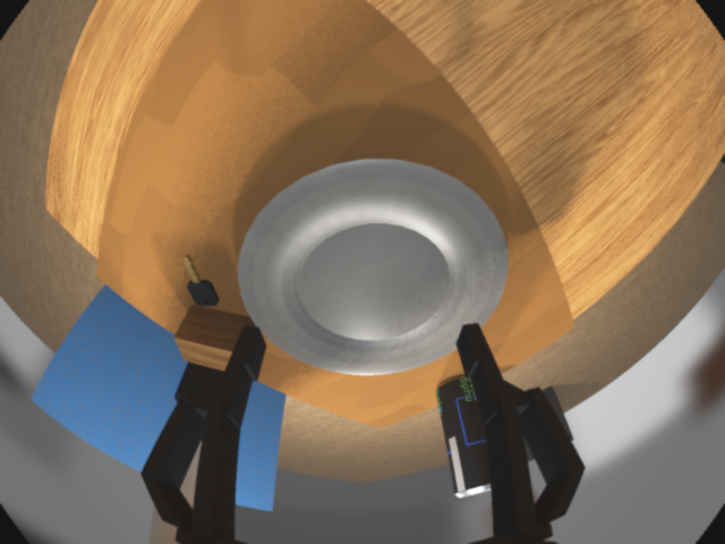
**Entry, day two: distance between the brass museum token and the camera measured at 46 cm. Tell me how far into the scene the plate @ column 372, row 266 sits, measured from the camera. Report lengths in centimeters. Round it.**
17 cm.

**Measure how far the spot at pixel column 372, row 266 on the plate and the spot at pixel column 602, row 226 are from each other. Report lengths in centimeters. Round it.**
20 cm.

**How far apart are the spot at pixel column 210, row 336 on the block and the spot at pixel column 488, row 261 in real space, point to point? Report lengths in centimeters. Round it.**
21 cm.

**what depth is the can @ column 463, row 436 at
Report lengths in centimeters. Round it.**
22 cm.

